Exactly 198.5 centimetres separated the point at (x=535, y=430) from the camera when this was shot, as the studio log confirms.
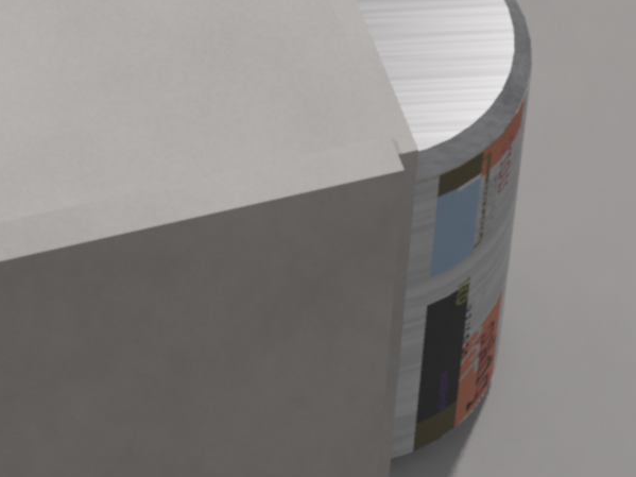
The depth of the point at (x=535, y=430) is 198.5 centimetres.
